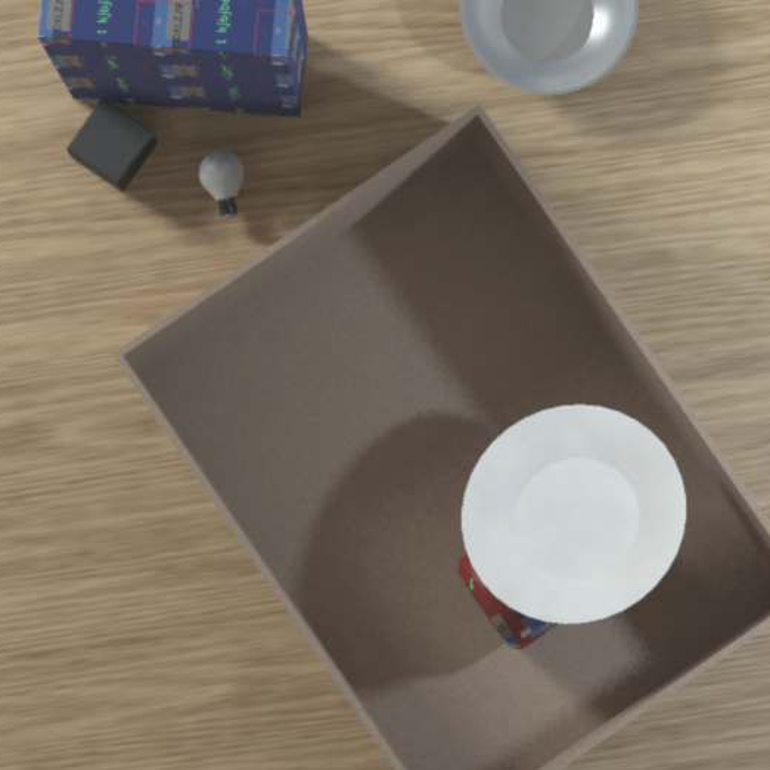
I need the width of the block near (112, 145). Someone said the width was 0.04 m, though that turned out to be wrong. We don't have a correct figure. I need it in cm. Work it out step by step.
Distance ≈ 236.5 cm
Edges: (83, 125), (140, 164)
Apparent span = √((140 - 83)² + (164 - 125)²) = 69 px
Focal length ≈ 3380 px
Actual span = distance · apparent span / focal length = 236.5 · 69 / 3380 = 4.8 cm
